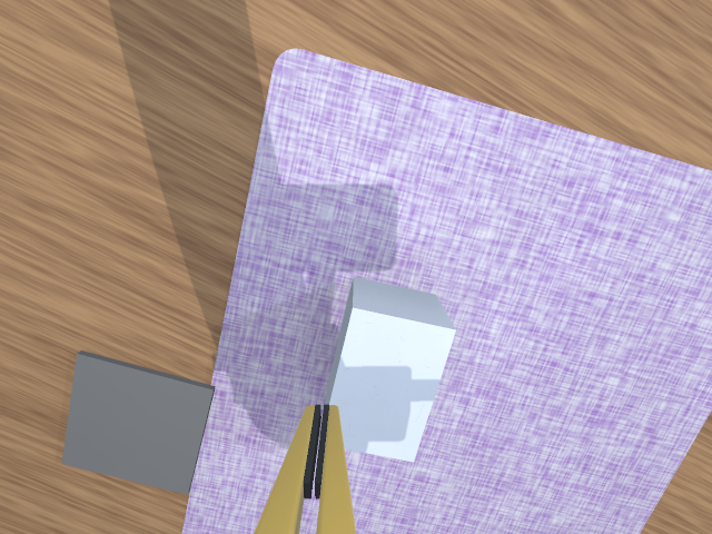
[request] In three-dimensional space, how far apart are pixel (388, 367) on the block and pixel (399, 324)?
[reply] Straight line: 2.3 centimeters.
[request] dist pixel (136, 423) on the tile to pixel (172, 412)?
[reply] approx 2.6 centimeters
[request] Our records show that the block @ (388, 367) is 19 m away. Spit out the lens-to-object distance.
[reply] About 19.3 centimeters, going by the photo. Is 19 m a typo?
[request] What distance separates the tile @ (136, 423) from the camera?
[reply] 25.6 centimeters or so.
